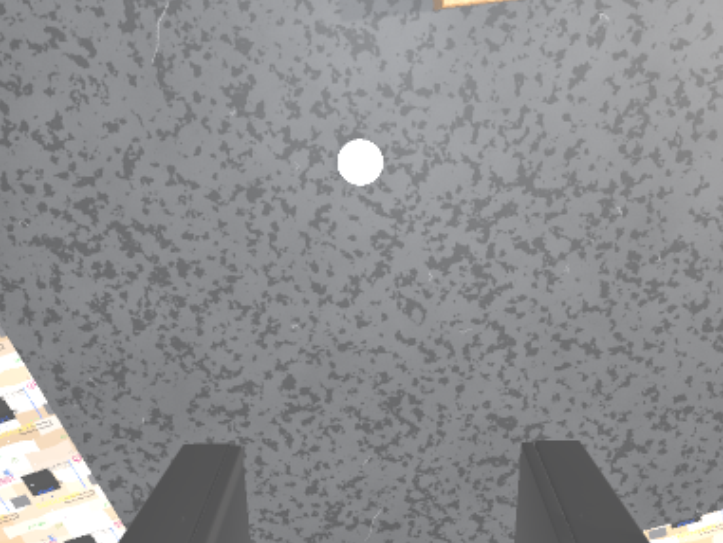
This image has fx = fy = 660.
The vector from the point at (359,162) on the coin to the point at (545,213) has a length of 4 in.
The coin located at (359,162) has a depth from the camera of 12 in.
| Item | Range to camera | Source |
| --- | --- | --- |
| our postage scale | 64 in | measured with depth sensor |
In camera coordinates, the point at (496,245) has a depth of 13 in.
